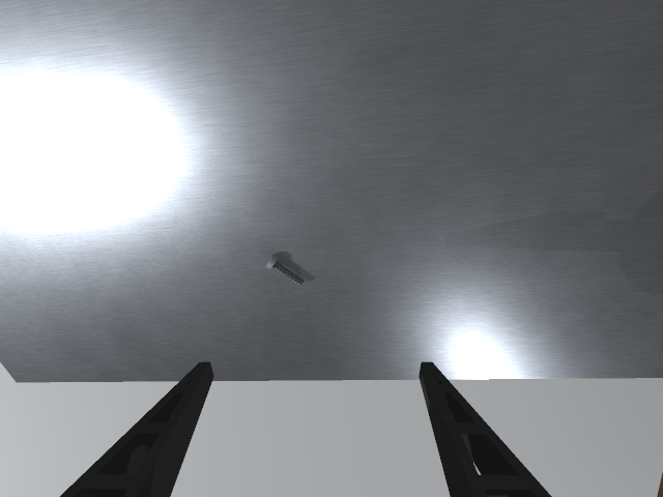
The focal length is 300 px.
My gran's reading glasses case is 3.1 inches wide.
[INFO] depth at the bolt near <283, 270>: 8.8 inches
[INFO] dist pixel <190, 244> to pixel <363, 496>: 14.5 inches
